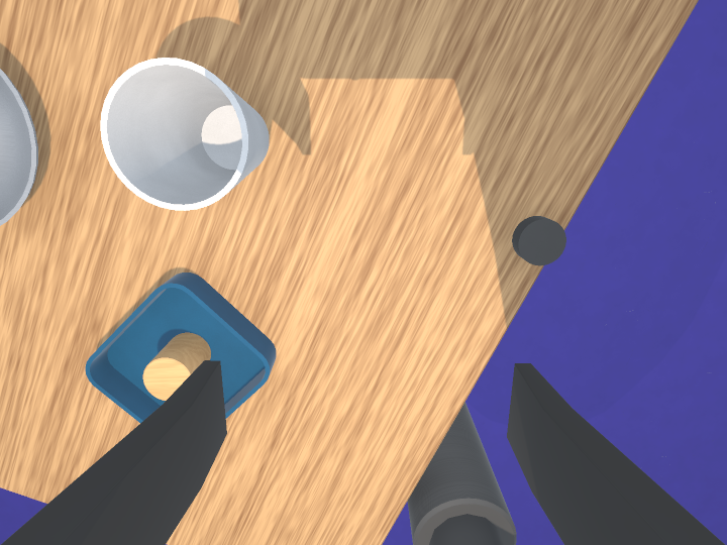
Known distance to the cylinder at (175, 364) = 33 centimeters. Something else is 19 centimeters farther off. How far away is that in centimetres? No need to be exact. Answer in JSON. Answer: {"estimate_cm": 52}
